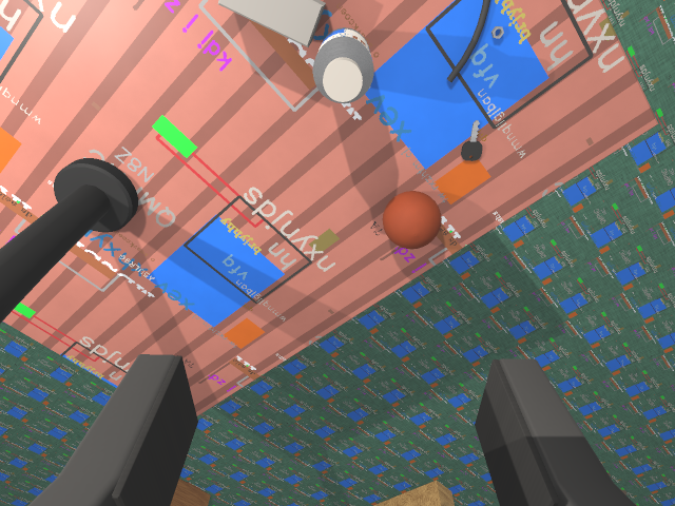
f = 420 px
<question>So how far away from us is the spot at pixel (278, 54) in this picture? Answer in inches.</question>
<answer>16.6 in</answer>
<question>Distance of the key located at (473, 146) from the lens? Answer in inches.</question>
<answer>18.3 in</answer>
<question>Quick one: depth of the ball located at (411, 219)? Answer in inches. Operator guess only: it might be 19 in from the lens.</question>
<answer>17.7 in</answer>
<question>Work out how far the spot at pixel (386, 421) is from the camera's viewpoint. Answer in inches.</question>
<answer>70.1 in</answer>
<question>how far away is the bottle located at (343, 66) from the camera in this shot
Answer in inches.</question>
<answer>12.3 in</answer>
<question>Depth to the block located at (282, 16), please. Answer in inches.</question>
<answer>14.3 in</answer>
